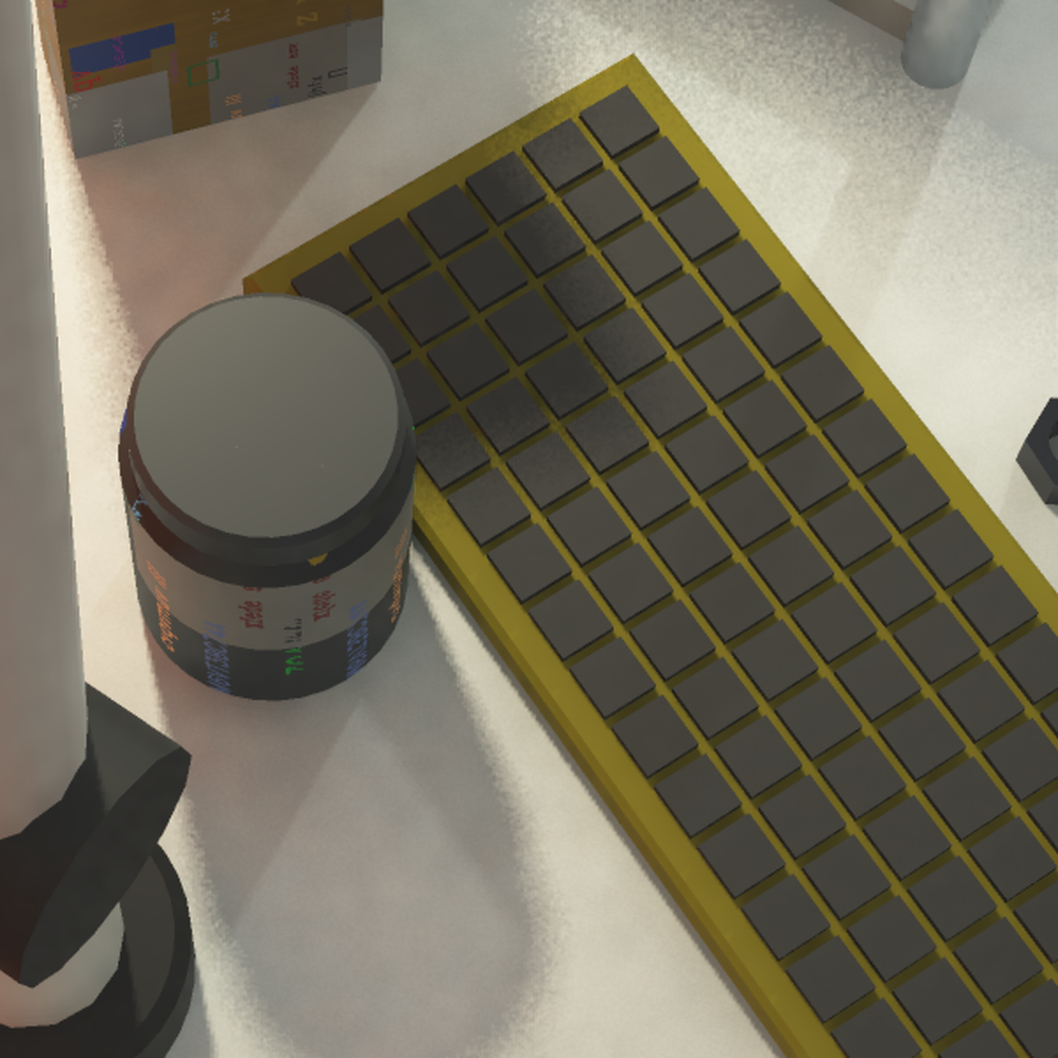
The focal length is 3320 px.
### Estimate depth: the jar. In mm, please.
777 millimeters

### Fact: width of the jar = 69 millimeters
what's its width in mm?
69 millimeters

